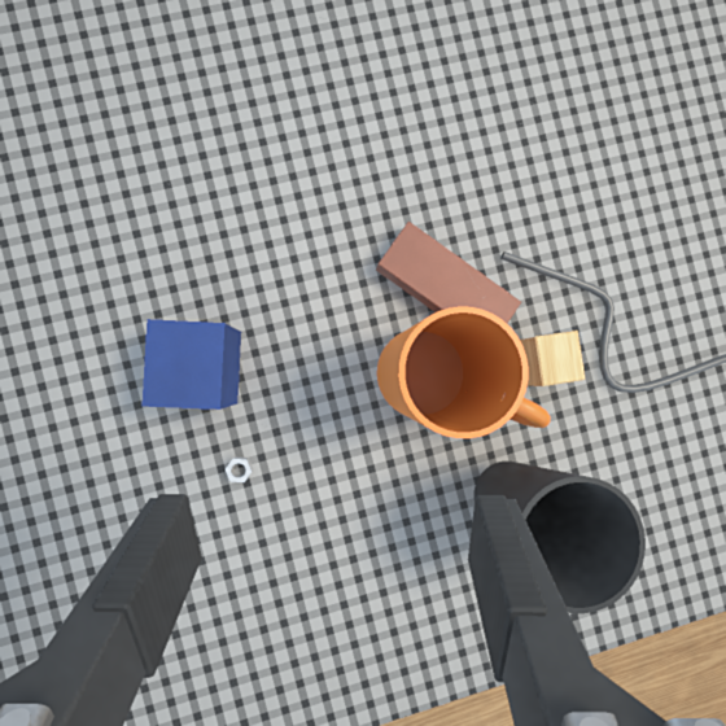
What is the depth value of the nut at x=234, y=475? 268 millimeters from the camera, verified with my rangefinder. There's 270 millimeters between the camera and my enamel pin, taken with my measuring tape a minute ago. 268 millimeters.
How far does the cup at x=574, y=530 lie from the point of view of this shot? 244 millimeters.
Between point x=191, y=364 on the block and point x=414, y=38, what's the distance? It comes to 244 millimeters.
